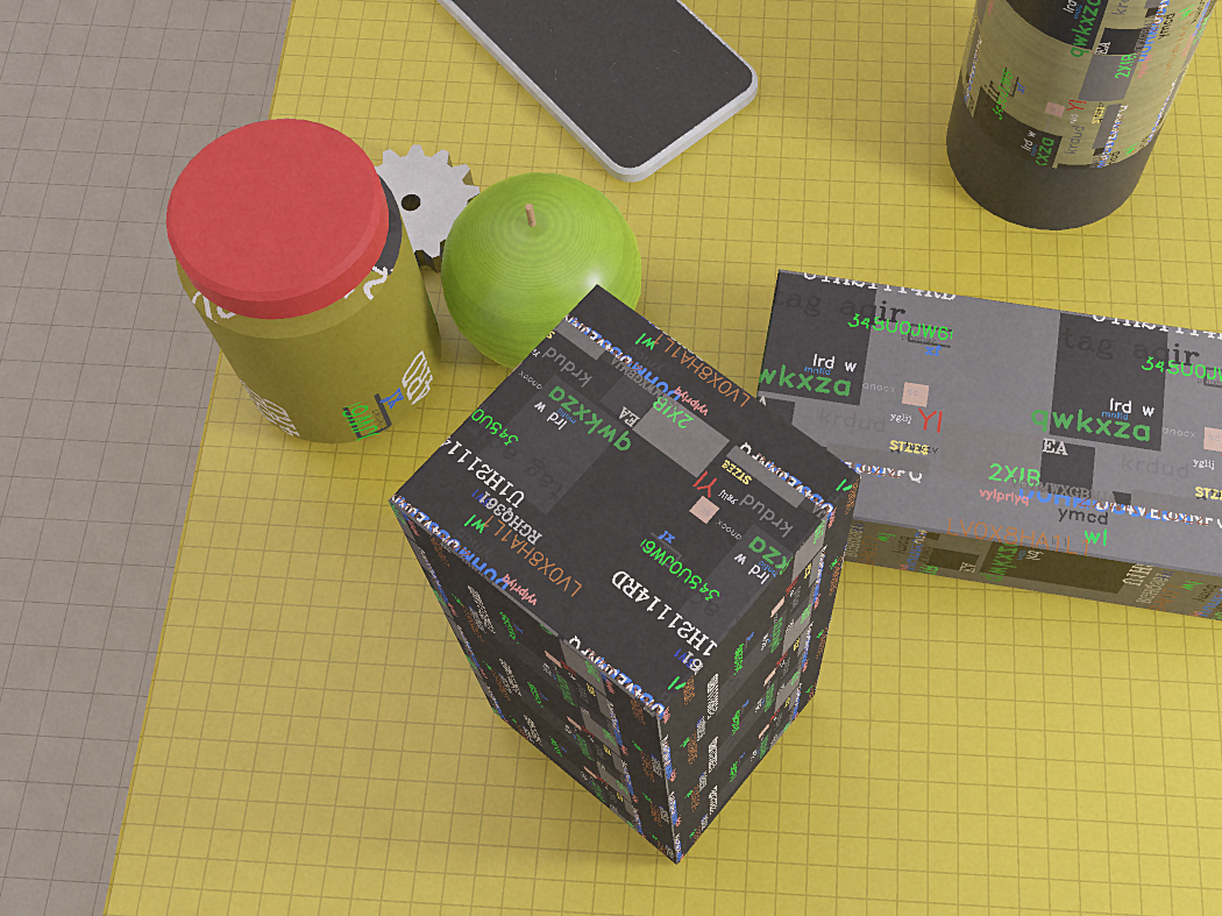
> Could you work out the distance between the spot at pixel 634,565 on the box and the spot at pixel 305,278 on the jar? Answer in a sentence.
It comes to 178 mm.
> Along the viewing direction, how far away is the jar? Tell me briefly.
Close to 468 mm.
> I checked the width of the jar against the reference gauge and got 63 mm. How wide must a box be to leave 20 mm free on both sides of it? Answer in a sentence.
Going by the figure you gave, it's 103 mm.
